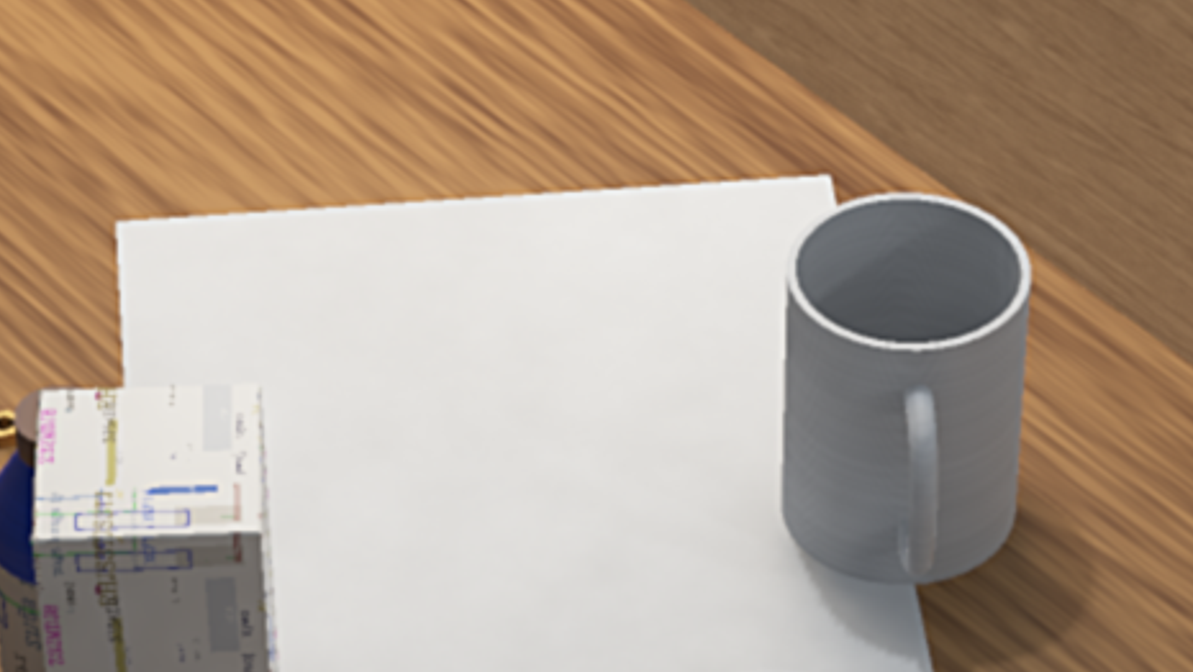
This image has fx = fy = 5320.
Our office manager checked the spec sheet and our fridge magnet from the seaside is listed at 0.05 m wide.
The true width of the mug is 0.08 m.
